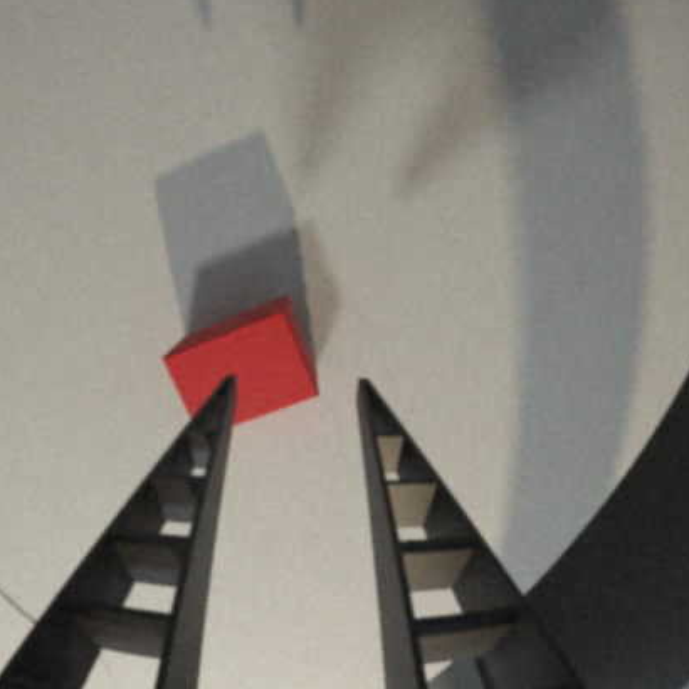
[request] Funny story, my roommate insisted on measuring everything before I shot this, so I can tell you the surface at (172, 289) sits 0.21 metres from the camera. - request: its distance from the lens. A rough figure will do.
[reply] The depth of the surface at (172, 289) is 0.21 metres.
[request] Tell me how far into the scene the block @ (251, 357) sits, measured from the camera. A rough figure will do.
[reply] In camera coordinates, the block @ (251, 357) has a depth of 0.18 metres.
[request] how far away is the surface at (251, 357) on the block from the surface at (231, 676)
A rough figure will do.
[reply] Between the surface at (251, 357) on the block and the surface at (231, 676), the distance is 0.3 metres.
